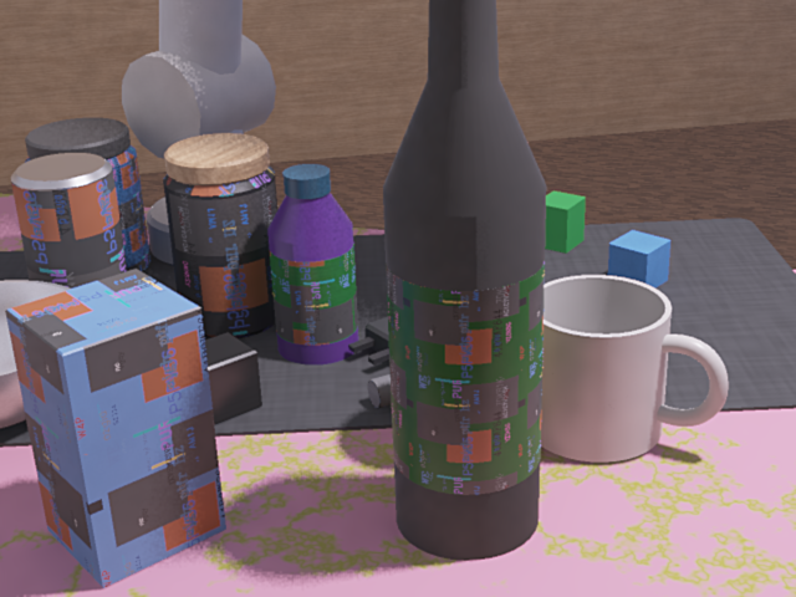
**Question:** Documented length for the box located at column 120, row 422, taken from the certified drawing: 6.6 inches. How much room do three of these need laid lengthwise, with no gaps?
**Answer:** 19.8 inches.

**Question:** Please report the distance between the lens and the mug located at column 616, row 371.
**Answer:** 29.1 inches.

